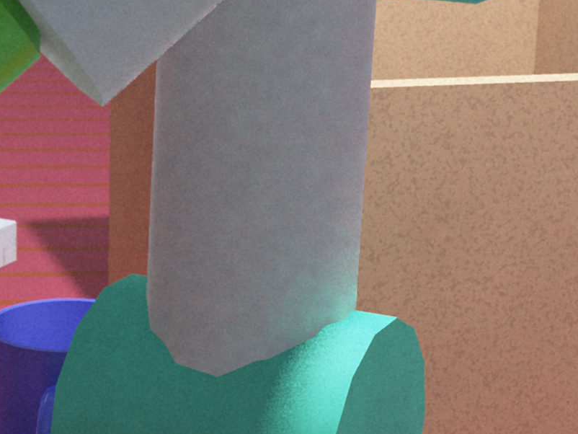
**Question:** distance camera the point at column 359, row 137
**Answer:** I'd estimate 668 mm.

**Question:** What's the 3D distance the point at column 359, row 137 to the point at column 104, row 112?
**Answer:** 1095 mm

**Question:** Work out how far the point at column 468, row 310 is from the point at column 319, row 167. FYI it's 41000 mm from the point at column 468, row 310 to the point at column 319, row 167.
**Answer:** Roughly 189 mm. The 41000 mm figure must have the wrong number or unit.

